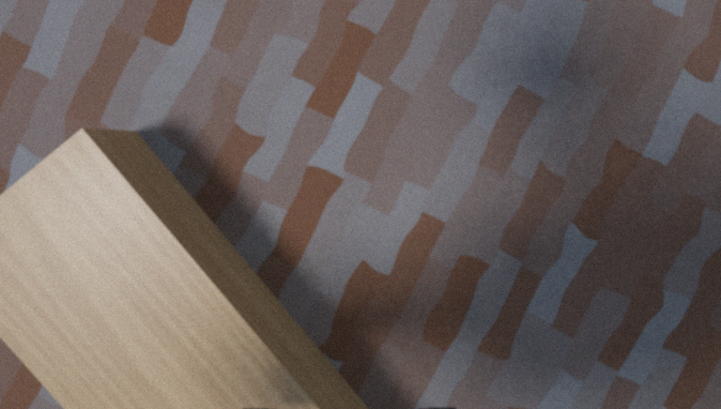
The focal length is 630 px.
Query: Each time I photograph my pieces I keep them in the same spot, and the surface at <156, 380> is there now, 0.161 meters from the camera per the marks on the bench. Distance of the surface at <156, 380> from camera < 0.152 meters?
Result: No.
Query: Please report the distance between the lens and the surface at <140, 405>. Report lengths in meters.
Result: 0.161
